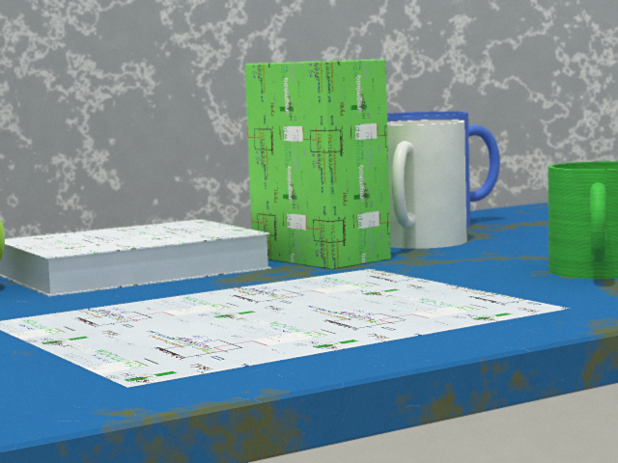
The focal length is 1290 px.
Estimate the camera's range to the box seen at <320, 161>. 97.2 cm
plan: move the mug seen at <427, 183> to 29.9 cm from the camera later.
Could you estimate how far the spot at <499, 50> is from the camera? 437.8 cm
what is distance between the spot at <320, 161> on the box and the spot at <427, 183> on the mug 12.7 cm
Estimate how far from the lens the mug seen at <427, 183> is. 106.1 cm
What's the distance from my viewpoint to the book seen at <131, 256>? 93.1 cm
